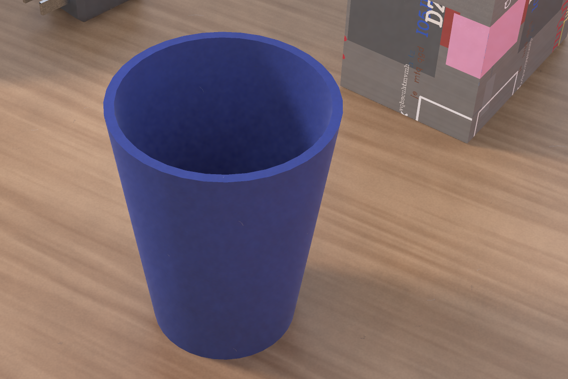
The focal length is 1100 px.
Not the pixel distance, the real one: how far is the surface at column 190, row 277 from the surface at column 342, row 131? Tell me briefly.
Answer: They're about 138 mm apart.
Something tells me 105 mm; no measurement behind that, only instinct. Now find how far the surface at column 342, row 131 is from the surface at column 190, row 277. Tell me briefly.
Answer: About 138 mm, straight-line.
